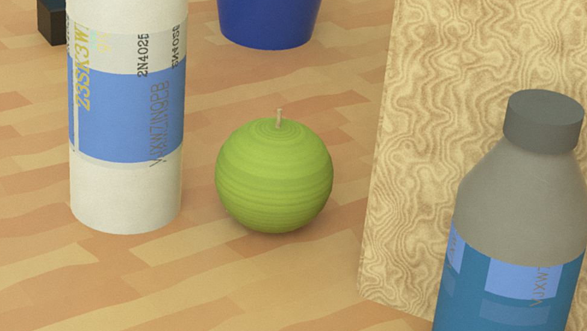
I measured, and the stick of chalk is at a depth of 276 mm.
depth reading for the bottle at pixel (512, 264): 470 mm
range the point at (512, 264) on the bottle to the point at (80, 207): 248 mm
